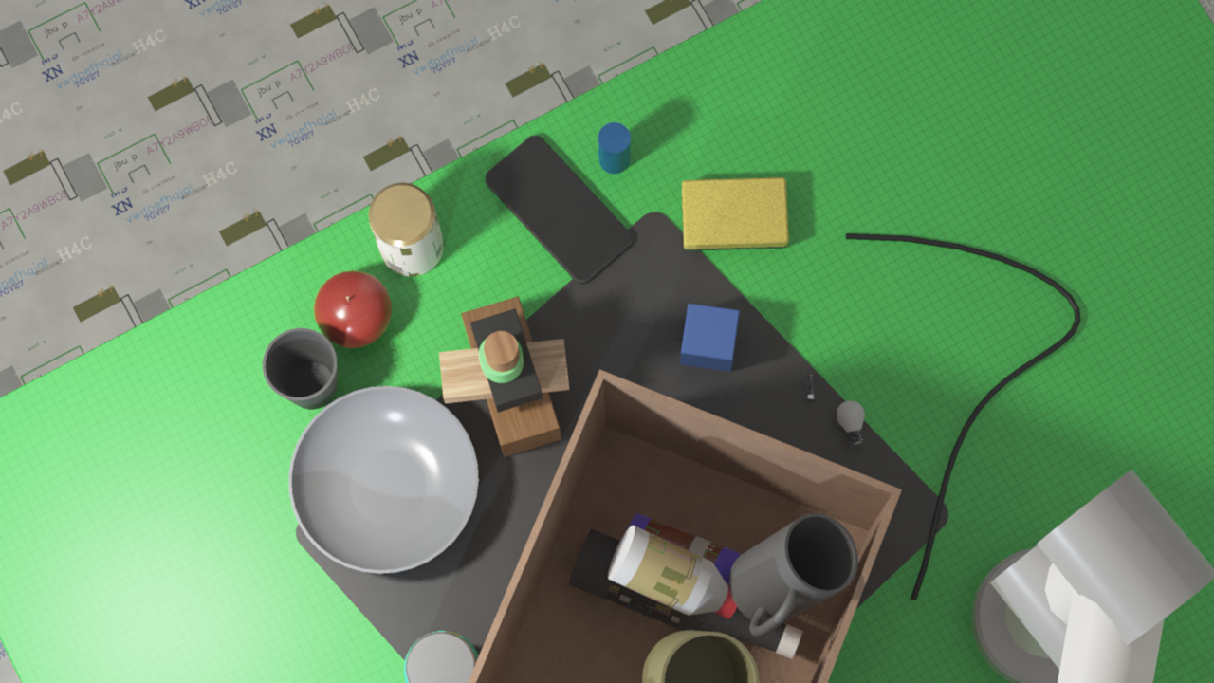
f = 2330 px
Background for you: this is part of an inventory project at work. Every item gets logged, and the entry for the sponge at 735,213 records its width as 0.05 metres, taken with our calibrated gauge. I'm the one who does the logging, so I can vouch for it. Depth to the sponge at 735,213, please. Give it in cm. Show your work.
Actual span ≈ 5.0 cm (given)
Edge pixels: (734, 179), (736, 249)
Span in pixels = sqrt((736 - 734)^2 + (249 - 179)^2) = 70 px
Depth = focal length * actual span / span in pixels = 2330 * 5.0 / 70 = 166.4 cm
